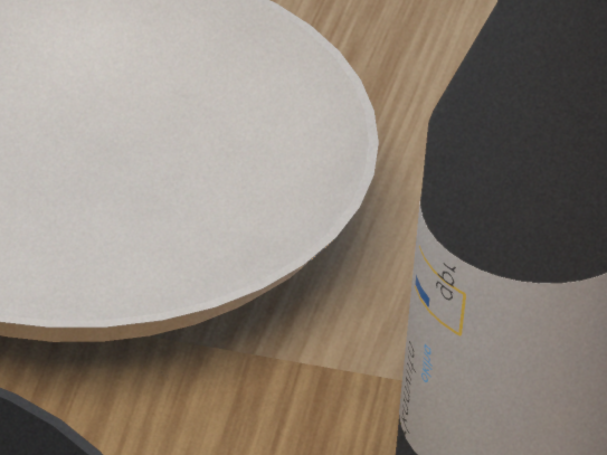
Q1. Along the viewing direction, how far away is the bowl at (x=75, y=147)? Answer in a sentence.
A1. Seen from the camera, the bowl at (x=75, y=147) lies at a depth of 0.944 metres.

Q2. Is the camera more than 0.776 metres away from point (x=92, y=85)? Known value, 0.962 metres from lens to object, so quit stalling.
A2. Yes

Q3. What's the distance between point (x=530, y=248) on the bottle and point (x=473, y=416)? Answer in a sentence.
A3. Going straight from point (x=530, y=248) on the bottle to point (x=473, y=416) covers 0.061 metres.

